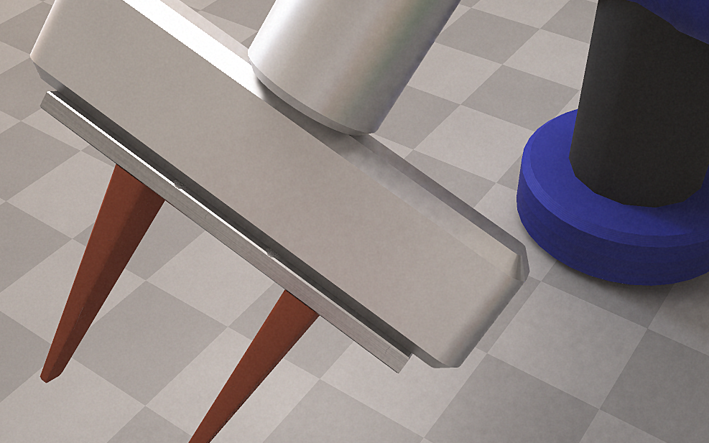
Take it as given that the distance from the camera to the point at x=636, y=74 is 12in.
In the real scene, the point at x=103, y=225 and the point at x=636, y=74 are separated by 8in, point to point.
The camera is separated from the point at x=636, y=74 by 12in.
